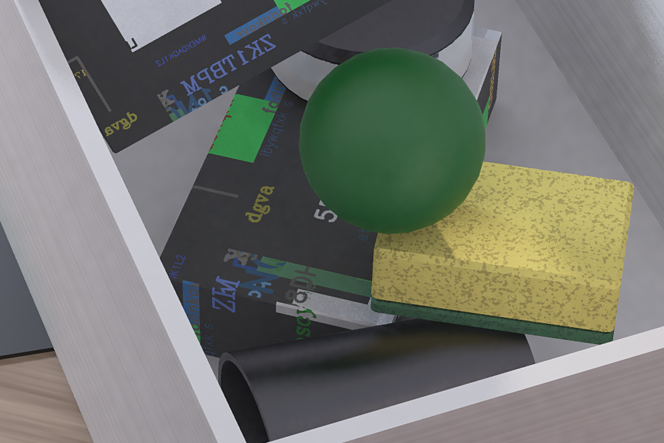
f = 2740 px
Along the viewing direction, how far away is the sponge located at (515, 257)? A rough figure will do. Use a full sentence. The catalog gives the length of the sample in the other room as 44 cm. The distance between the lens and the sponge located at (515, 257) is 99 cm.
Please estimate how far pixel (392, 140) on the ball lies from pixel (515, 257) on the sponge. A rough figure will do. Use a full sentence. In the real scene, pixel (392, 140) on the ball and pixel (515, 257) on the sponge are separated by 7 cm, point to point.
